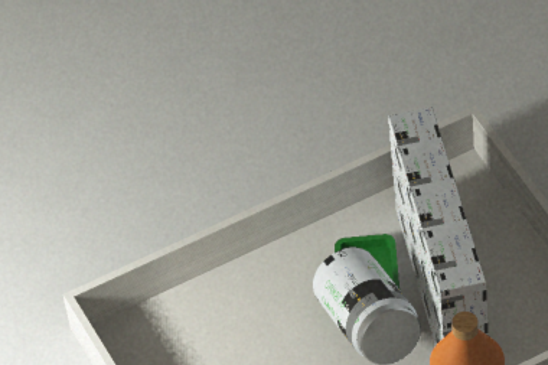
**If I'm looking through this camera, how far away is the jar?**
About 3.81m

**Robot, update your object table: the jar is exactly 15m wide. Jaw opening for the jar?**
I think there's been a mix-up: it looks like 0.09m, not 15m.

